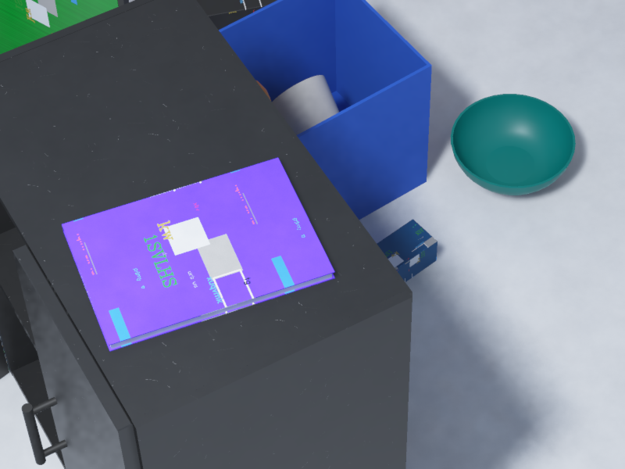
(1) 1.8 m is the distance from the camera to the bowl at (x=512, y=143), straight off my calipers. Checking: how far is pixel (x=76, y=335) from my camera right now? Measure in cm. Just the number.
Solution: 121
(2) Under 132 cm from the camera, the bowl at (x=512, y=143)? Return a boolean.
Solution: False
